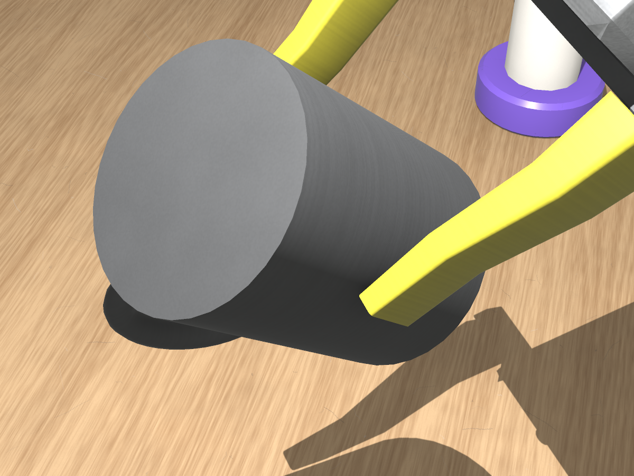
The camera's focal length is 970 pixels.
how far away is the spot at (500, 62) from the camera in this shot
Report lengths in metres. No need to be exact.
0.84 m
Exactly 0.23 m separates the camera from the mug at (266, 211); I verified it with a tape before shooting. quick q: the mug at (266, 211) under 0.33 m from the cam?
Yep
